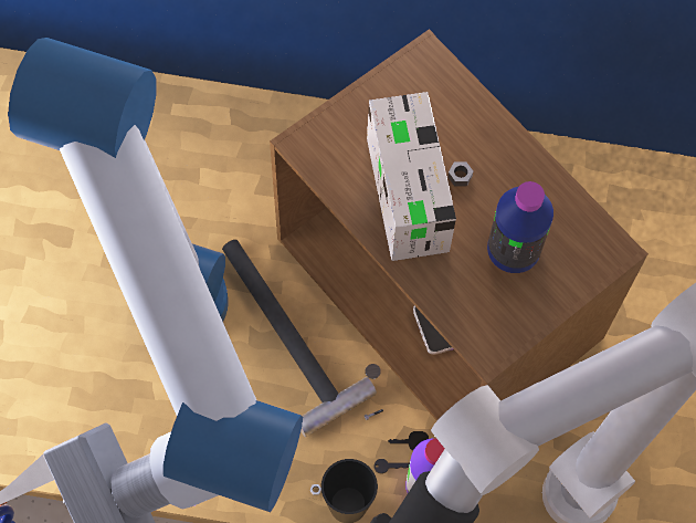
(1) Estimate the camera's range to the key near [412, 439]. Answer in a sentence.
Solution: Seen from the camera, the key near [412, 439] lies at a depth of 6 ft.
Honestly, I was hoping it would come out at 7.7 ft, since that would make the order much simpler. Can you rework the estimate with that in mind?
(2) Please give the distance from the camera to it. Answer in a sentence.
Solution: In camera coordinates, the key near [412, 439] has a depth of 6 ft.
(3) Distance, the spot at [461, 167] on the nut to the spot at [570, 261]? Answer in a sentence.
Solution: In the real scene, the spot at [461, 167] on the nut and the spot at [570, 261] are separated by 0.6 ft, point to point.
